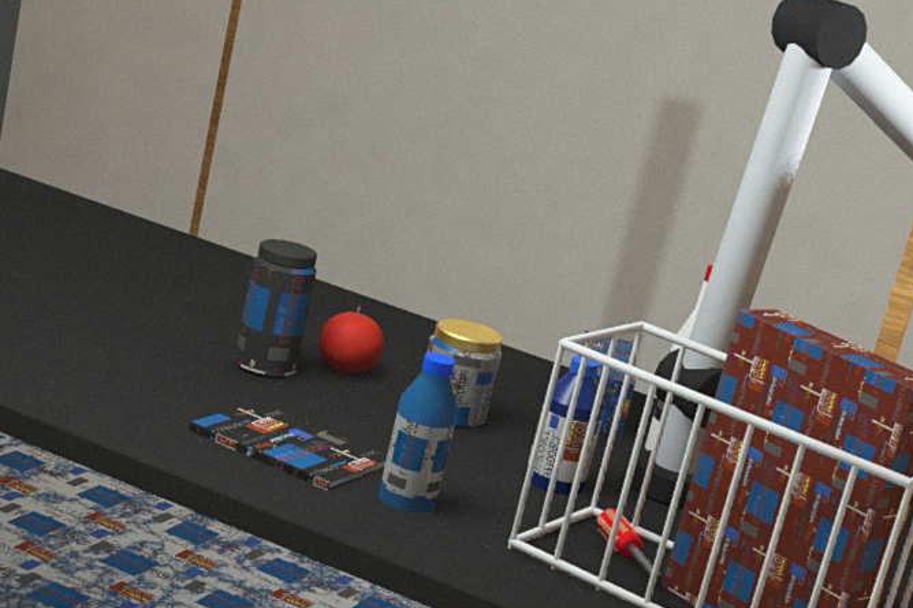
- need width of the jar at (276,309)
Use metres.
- ~0.07m
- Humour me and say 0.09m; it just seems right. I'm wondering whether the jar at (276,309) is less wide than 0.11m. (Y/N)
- Y
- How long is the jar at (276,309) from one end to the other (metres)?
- ~0.15m
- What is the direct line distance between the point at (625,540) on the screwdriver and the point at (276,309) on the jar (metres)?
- ~0.51m
